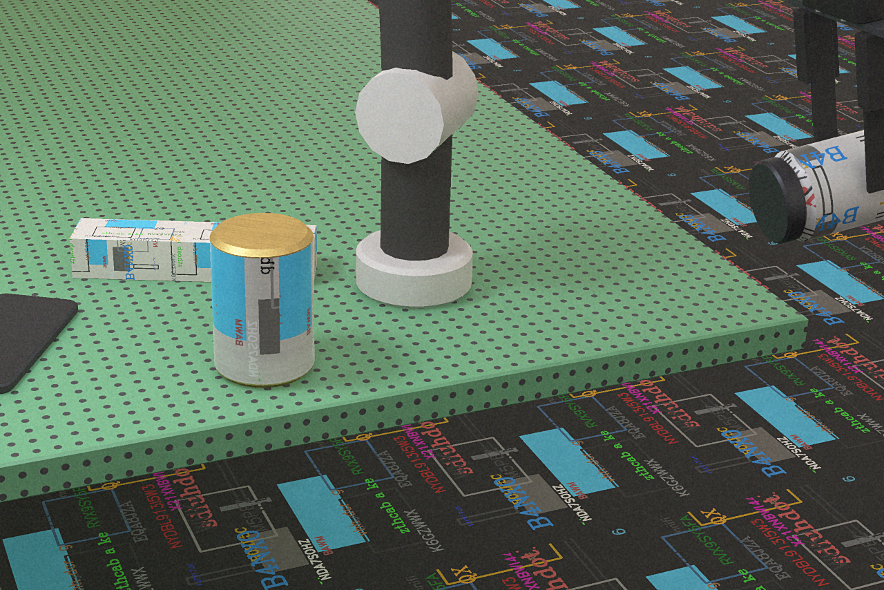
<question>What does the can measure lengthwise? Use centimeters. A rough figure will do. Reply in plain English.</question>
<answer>close to 13 centimetres</answer>
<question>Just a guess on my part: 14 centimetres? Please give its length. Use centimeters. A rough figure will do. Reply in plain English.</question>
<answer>close to 13 centimetres</answer>
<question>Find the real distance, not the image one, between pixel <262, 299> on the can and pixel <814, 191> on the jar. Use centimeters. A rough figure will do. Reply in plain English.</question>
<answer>Just about 39 centimetres.</answer>
